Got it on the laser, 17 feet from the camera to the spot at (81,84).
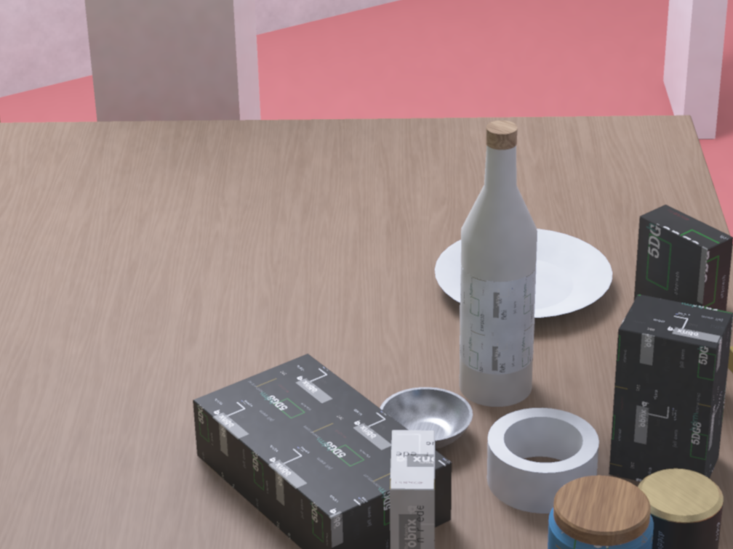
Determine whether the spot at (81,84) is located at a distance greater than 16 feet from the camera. yes
